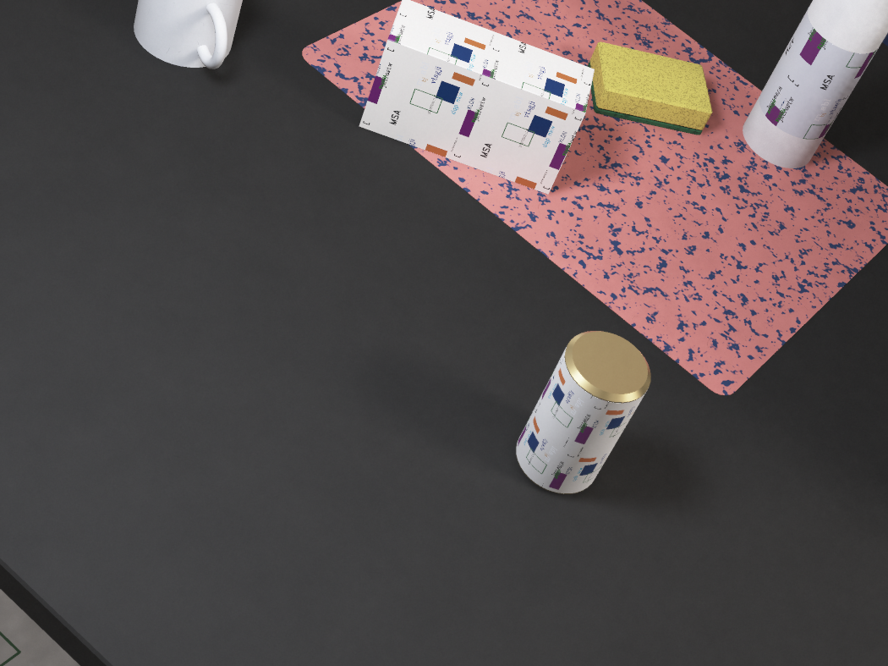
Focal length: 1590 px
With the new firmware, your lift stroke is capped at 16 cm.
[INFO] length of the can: 13 cm
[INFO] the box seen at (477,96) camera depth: 136 cm
